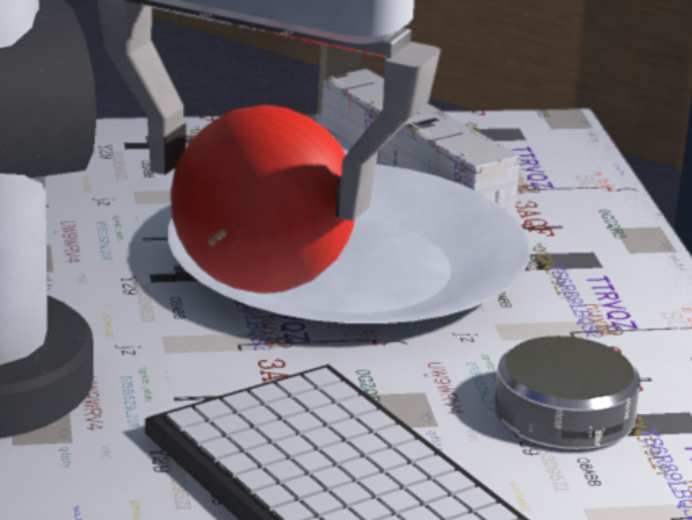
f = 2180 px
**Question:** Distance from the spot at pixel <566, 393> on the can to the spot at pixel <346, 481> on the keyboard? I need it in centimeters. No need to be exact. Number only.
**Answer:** 15

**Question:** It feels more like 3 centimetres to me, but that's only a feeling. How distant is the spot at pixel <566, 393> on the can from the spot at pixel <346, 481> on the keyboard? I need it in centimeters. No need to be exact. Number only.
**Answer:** 15

